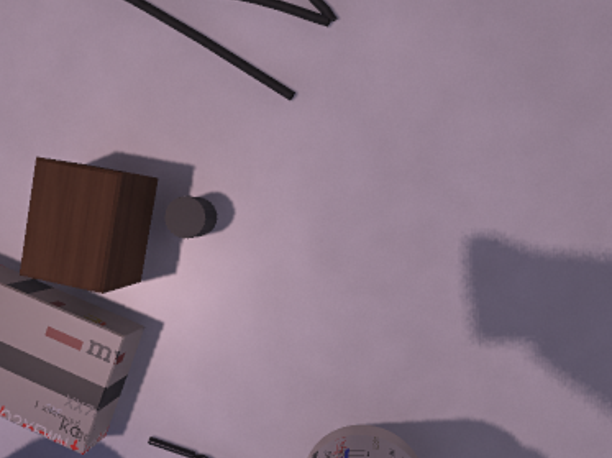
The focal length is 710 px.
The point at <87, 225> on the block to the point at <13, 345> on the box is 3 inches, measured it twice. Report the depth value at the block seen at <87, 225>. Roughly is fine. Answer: 11 inches
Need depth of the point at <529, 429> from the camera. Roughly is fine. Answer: 13 inches
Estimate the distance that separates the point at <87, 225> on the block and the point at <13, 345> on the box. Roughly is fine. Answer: 3 inches
